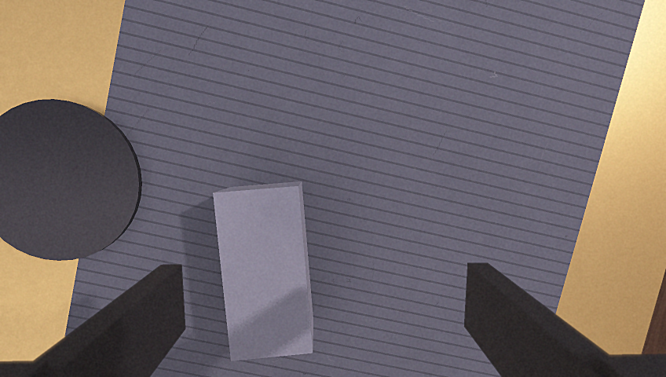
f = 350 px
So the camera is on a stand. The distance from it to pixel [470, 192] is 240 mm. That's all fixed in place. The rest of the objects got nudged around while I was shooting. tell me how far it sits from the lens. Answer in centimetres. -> 24 cm
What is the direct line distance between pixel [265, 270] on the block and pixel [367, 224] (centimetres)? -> 7.7 cm
